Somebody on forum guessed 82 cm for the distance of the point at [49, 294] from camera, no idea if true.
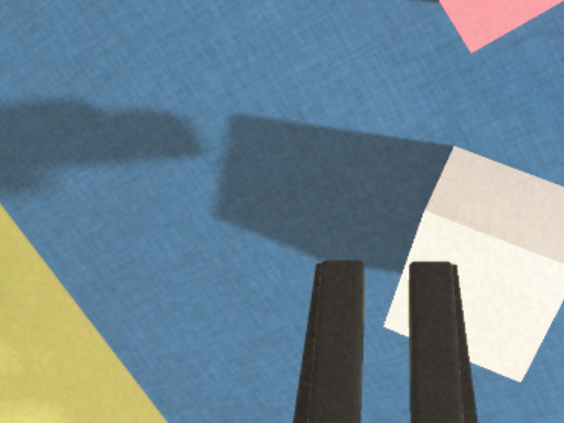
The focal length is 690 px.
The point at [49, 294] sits 146.4 cm from the camera.
